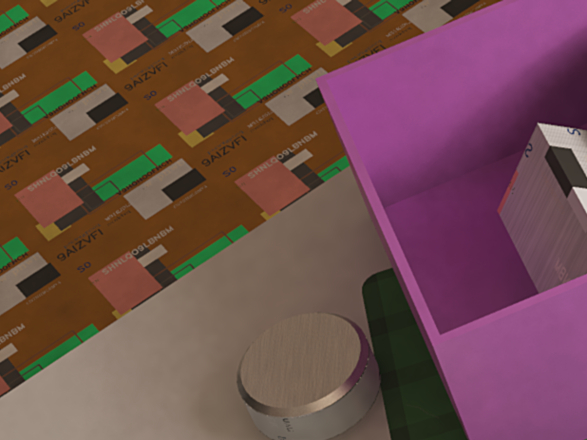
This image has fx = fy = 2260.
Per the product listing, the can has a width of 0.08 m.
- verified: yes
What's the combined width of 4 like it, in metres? 0.32 m
